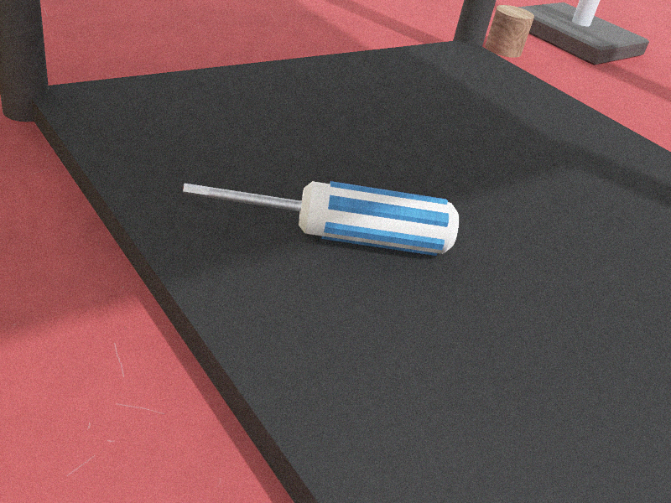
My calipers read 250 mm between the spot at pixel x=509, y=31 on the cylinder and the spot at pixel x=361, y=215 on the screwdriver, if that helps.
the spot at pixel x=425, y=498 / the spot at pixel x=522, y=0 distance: 465 mm
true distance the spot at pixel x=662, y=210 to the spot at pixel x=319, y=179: 139 mm
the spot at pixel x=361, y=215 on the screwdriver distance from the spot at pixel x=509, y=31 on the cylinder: 250 mm
